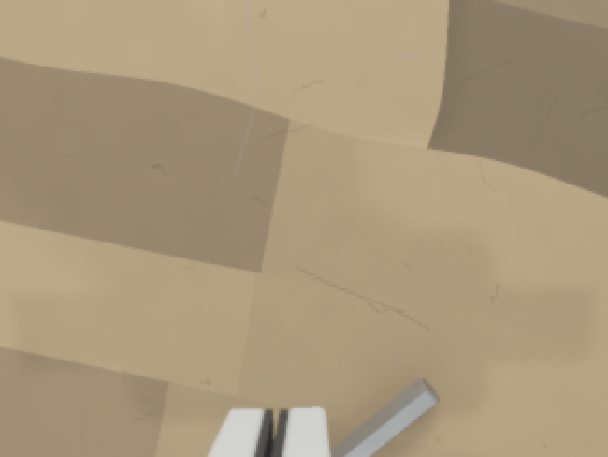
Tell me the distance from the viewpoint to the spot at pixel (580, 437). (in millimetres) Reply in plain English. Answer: Approximately 180 millimetres.
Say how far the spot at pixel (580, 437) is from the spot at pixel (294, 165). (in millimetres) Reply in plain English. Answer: I get 109 millimetres.
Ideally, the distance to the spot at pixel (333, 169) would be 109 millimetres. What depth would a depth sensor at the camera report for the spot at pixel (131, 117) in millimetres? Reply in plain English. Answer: Its depth is about 166 millimetres.
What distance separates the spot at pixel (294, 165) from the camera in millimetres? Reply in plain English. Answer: That's 166 millimetres.
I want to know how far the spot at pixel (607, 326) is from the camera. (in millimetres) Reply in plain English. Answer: The depth is 172 millimetres.
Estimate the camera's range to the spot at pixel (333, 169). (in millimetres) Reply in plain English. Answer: Somewhere near 166 millimetres.
